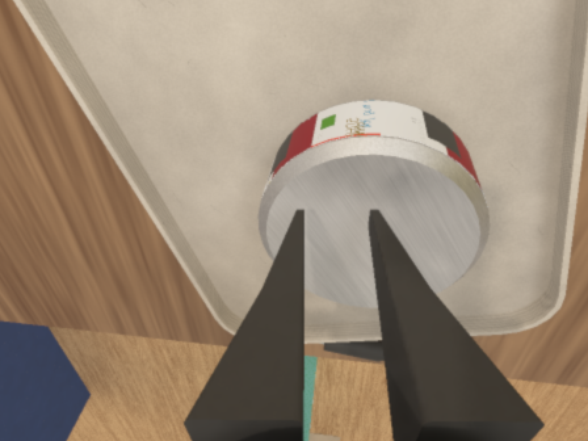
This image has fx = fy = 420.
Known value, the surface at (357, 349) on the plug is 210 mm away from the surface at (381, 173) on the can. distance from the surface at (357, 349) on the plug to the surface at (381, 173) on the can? 210 mm, as you mentioned.
